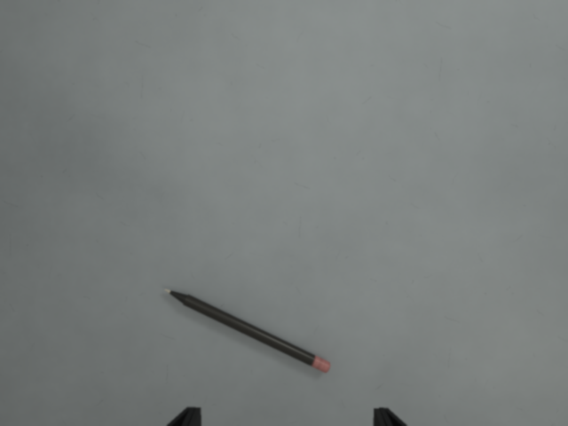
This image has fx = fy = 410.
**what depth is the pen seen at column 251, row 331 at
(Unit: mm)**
308

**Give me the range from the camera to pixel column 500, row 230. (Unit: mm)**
311

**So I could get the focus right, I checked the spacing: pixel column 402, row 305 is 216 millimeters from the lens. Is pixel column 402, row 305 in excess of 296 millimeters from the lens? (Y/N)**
N

